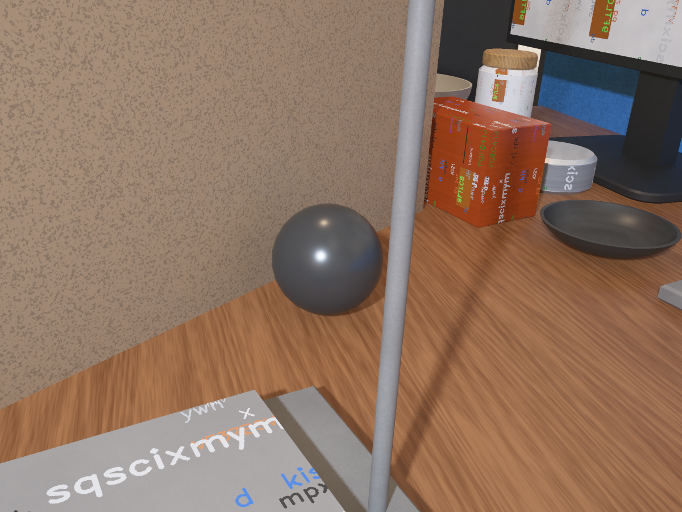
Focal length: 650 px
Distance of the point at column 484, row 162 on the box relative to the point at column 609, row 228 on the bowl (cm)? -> Approximately 12.2 cm.
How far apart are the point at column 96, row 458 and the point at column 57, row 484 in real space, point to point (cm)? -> The distance is about 1.6 cm.
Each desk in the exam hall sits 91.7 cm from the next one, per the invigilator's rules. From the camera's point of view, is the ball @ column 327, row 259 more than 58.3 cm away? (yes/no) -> no
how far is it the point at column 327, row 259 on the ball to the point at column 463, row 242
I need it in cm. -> It's about 18.7 cm.
